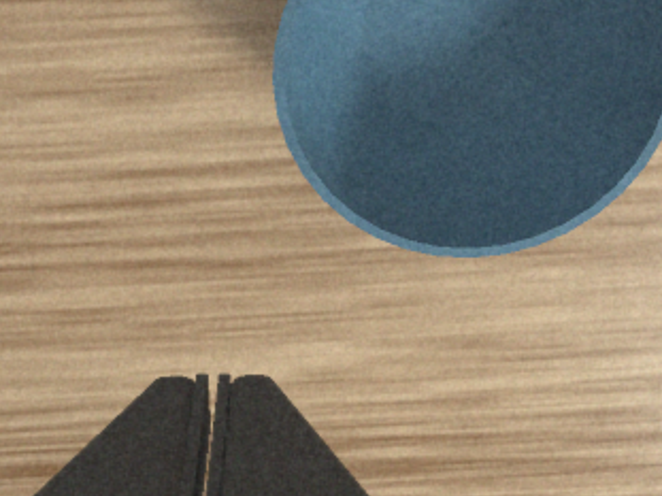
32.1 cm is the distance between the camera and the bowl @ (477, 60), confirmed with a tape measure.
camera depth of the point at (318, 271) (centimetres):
35.5
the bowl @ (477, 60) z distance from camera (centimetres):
32.1
